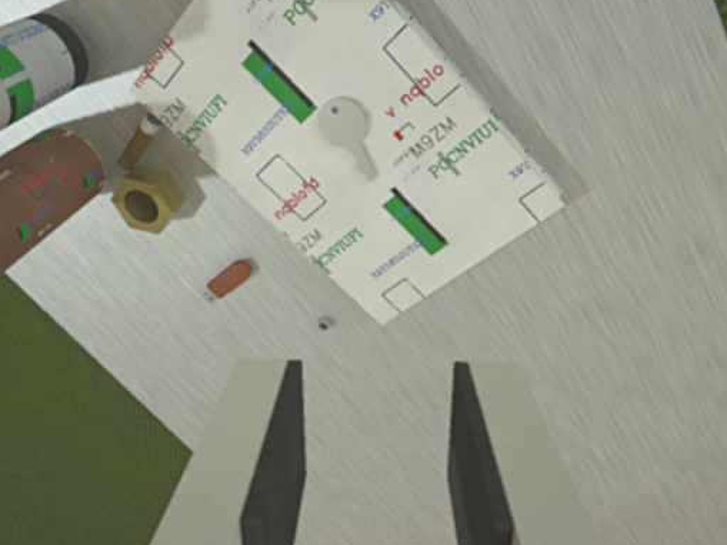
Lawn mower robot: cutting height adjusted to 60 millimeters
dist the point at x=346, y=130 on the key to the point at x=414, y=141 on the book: 39 millimeters
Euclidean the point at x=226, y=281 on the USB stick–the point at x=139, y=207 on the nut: 78 millimeters
